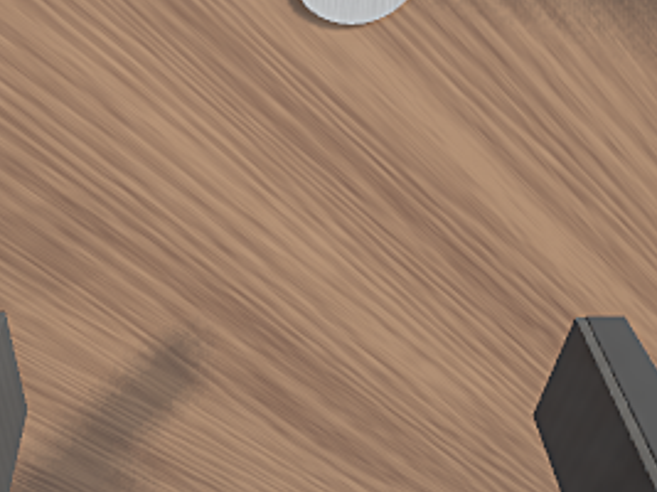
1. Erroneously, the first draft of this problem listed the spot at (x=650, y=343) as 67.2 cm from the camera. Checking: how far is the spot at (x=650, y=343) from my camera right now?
21.1 cm
